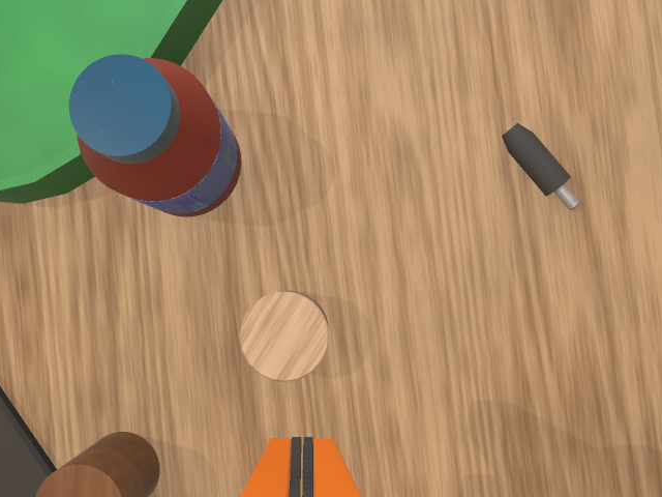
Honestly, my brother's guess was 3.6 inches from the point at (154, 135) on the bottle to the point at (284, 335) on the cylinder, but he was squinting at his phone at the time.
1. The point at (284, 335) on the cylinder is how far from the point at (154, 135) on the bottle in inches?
Looks like 3.7 inches.
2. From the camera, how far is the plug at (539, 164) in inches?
Estimated at 11.3 inches.
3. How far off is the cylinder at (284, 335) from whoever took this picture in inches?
10.1 inches from the camera.
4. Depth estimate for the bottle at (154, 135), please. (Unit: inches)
About 7.8 inches from the camera.
